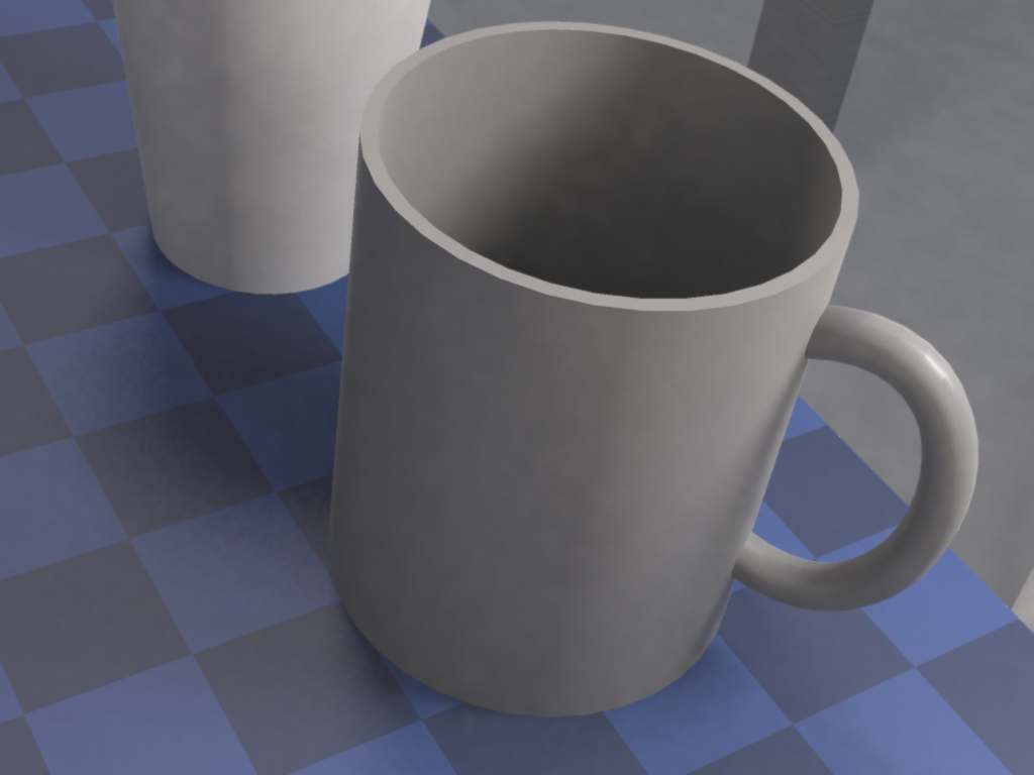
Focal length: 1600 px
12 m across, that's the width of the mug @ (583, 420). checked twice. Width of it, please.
About 11.5 centimetres, going by the photo. Is 12 m a typo?

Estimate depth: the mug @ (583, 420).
around 26.9 centimetres

